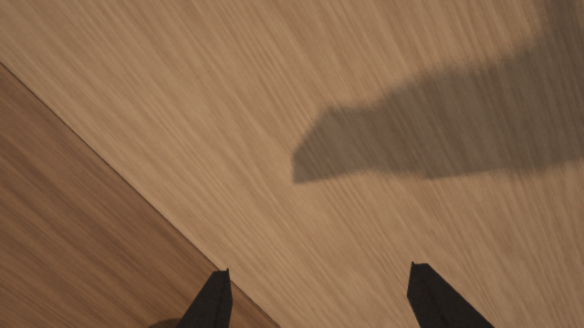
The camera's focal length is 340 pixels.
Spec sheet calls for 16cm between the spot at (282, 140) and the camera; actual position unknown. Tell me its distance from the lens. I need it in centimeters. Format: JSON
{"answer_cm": 17.2}
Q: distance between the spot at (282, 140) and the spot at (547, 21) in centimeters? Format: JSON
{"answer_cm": 13}
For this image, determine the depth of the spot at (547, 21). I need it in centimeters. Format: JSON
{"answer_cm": 15.2}
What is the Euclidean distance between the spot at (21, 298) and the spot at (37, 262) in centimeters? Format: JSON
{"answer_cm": 3.2}
